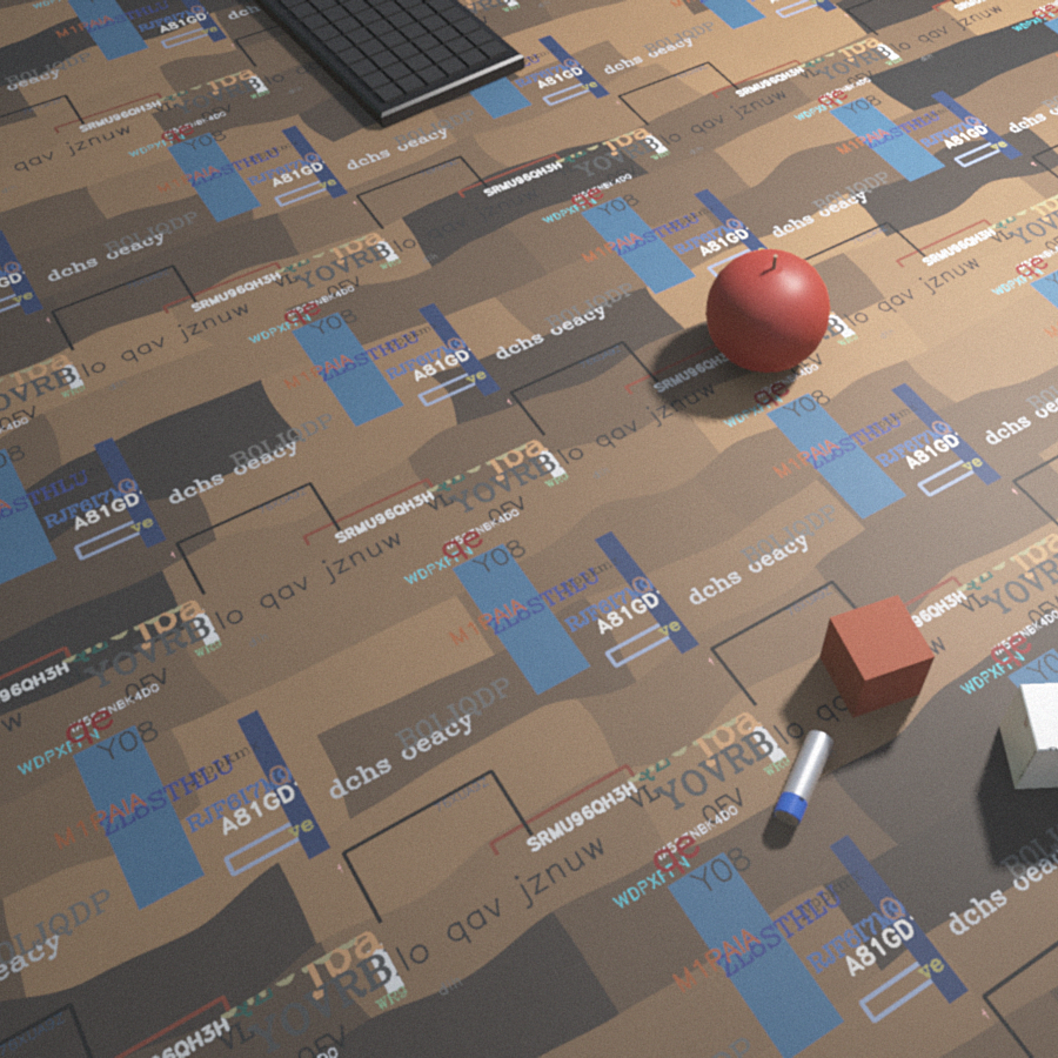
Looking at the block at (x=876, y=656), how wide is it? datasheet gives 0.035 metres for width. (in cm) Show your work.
Physical size = 3.5 cm (as stated)
So the width is 3.5 cm.
